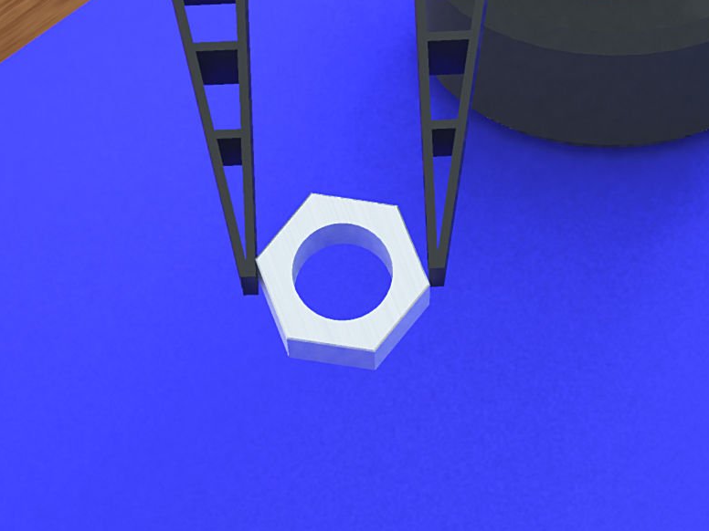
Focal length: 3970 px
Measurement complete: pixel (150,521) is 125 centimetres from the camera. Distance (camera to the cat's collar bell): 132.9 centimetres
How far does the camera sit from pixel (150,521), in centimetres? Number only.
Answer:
125
